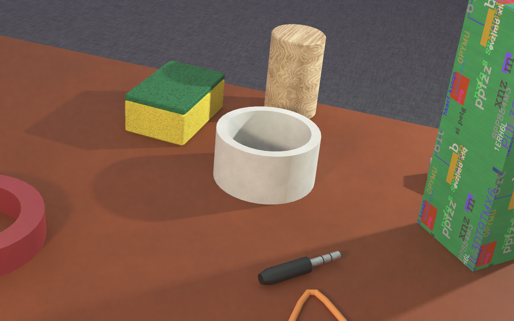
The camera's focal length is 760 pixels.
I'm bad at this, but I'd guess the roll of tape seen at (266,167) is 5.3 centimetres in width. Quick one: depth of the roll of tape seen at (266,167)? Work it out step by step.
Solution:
Physical size ≈ 9.0 cm
Endpoints: (214, 150), (317, 160)
Size in pixels = sqrt((317 - 214)^2 + (160 - 150)^2) = 103 px
Distance = focal length * physical size / size in pixels = 760 * 9.0 / 103 = 66.4 cm
